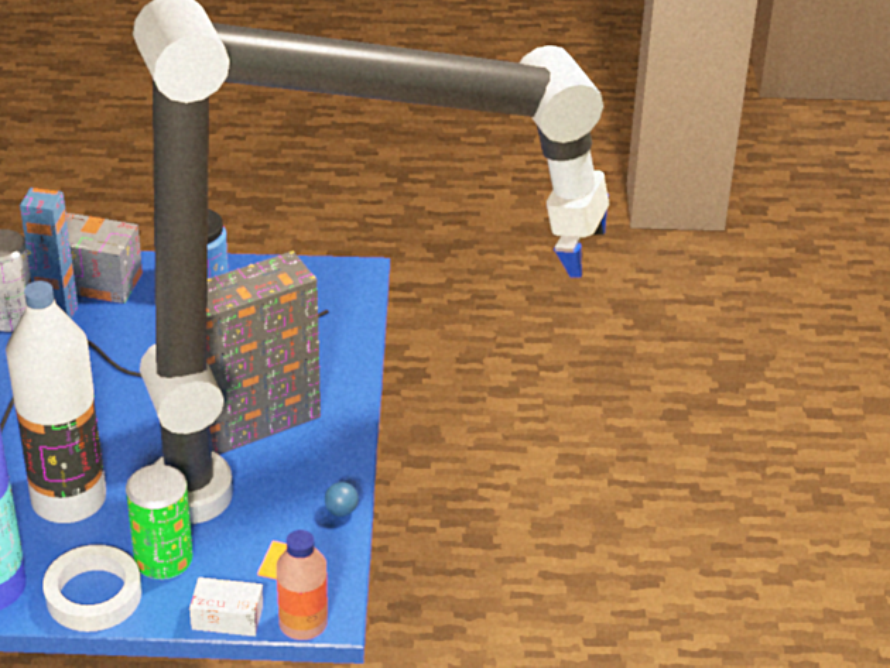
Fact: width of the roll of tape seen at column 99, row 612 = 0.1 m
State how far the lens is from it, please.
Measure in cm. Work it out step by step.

True size = 10.0 cm (your figure)
Edges: (46, 594), (138, 581)
Apparent size = √((138 - 46)² + (594 - 581)²) = 93 px
Focal length ≈ 1940 px
Distance from the camera = focal length × true size / apparent size = 1940 × 10.0 / 93 = 208.6 cm
